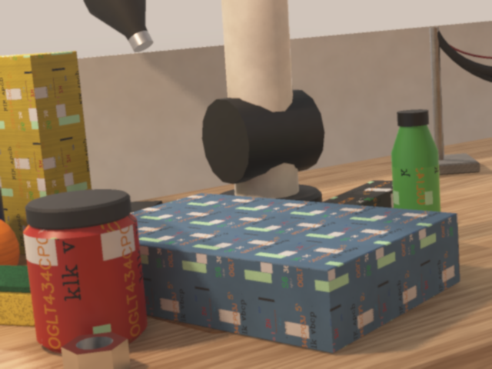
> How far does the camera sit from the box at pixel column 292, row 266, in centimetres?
61.9 cm.
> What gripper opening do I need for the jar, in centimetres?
8 cm.
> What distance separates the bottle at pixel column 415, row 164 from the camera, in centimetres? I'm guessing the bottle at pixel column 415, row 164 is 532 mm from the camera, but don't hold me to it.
85.9 cm.
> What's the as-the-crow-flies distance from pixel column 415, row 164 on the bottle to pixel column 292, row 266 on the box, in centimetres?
28.3 cm.
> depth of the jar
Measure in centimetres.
63.4 cm.
